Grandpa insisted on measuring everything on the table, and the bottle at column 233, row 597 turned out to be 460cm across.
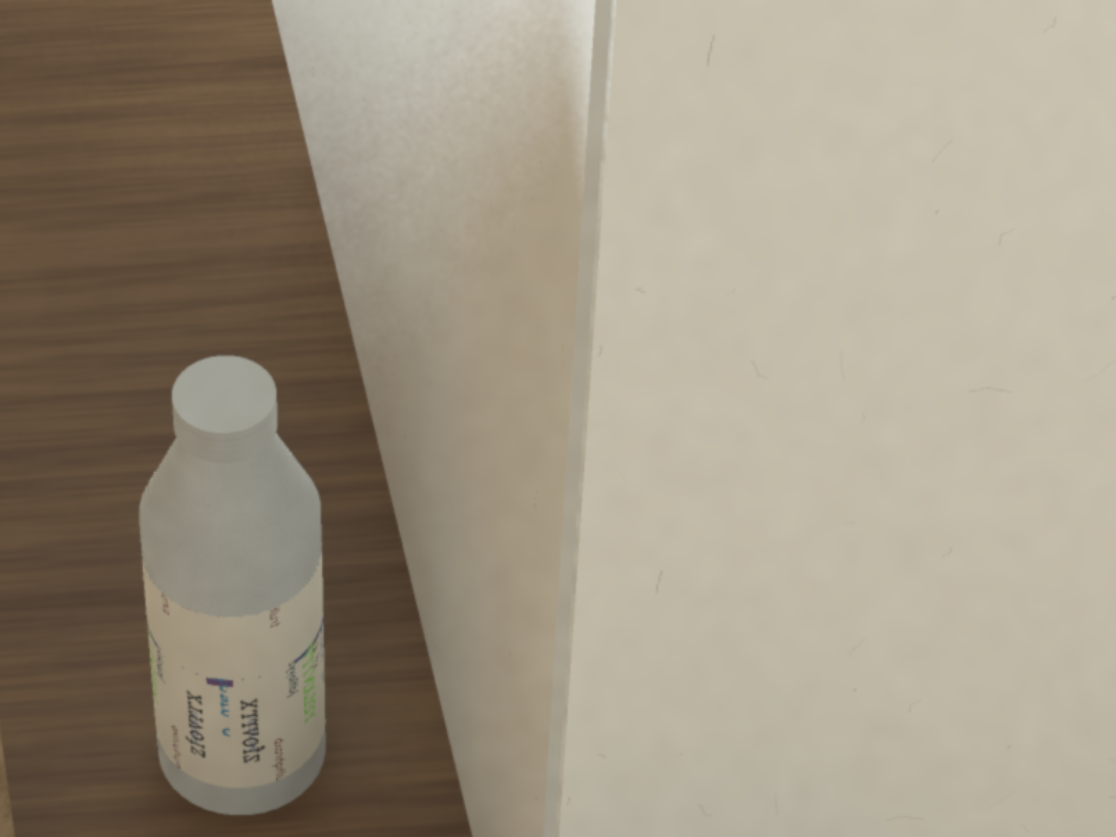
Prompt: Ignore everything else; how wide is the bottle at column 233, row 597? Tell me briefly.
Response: I think there's been a mix-up: it looks like 5cm, not 460cm.

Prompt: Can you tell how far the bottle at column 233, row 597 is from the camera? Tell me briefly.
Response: 106cm.

